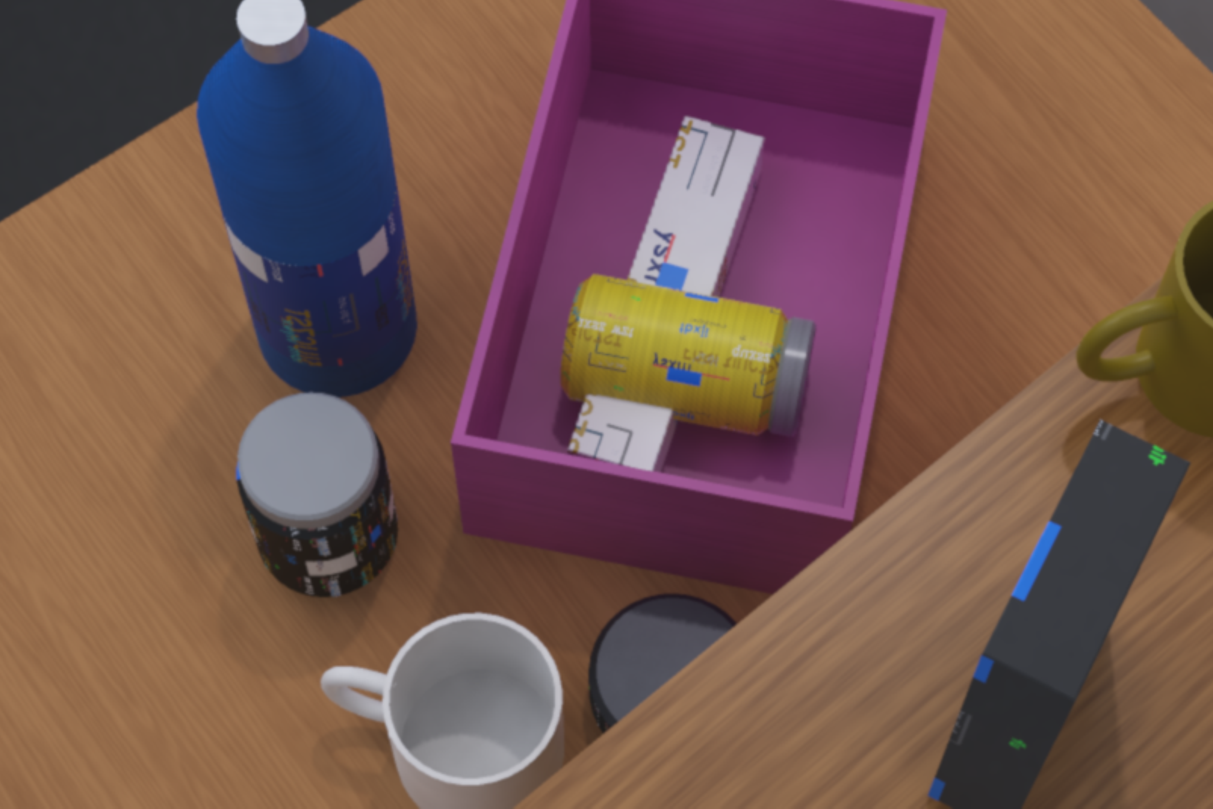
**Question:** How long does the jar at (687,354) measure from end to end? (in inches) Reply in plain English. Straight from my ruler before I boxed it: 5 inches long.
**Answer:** 5 inches.

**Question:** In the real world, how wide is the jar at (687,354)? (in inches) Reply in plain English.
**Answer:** 3 inches wide.

